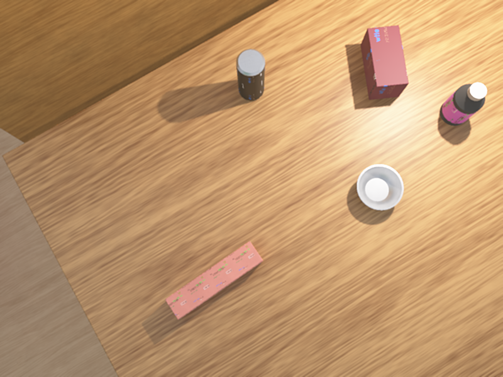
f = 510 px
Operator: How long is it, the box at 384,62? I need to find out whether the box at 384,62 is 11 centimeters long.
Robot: Roughly 13.9 centimeters
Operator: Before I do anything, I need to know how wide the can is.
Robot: Roughly 5 centimeters
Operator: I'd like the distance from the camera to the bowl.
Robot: Roughly 100.4 centimeters
